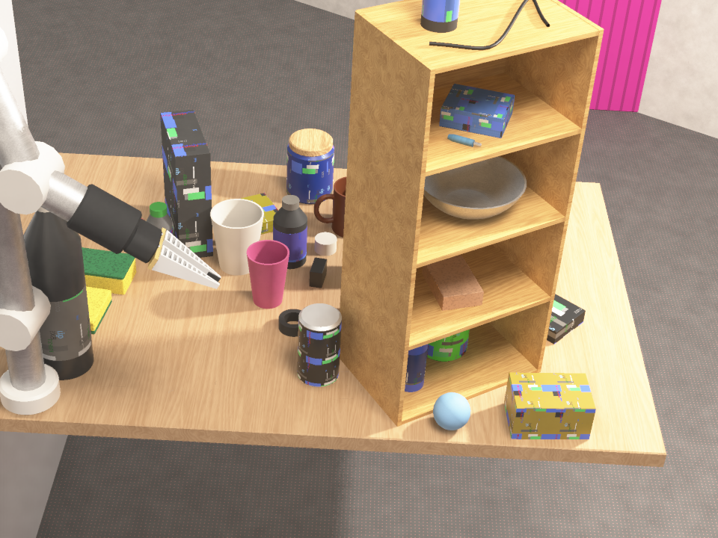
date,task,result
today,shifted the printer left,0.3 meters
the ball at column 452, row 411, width Roughly 0.05 meters.
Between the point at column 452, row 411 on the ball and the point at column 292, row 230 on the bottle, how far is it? Roughly 0.48 meters.
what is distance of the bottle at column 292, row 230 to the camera Roughly 2.09 meters.
